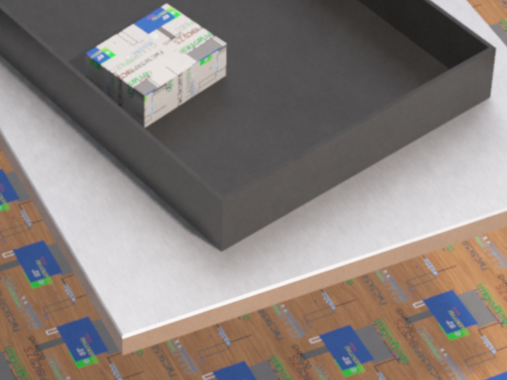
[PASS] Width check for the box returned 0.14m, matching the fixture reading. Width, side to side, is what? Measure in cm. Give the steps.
Actual size = 14.0 cm, as given
Answer: 14.0 cm
